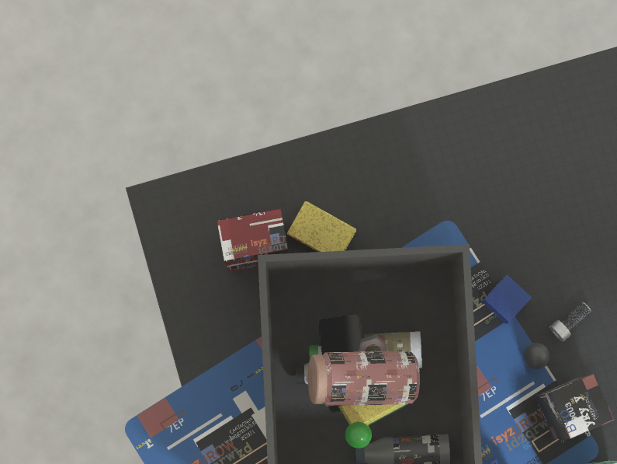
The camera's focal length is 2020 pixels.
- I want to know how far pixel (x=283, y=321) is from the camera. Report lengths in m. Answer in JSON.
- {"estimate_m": 3.06}
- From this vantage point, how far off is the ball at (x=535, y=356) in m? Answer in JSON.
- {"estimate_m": 3.02}
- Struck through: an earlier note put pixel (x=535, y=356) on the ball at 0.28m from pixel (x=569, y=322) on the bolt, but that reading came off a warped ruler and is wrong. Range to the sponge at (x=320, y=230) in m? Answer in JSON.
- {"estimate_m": 3.05}
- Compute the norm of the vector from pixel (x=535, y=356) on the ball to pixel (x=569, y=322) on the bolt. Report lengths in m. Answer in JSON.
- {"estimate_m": 0.08}
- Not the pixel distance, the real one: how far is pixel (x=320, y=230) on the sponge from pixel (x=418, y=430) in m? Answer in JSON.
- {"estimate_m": 0.34}
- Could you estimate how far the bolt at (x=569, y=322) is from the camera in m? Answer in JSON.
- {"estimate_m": 3.04}
